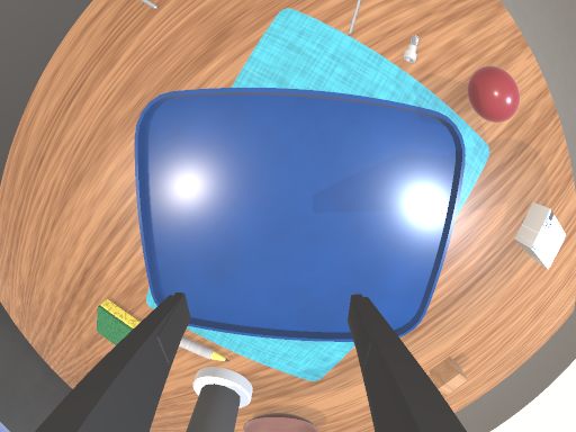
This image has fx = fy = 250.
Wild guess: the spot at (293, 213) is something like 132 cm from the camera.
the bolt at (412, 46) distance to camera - 17 cm
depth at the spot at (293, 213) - 23 cm
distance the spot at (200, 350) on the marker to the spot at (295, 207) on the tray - 22 cm
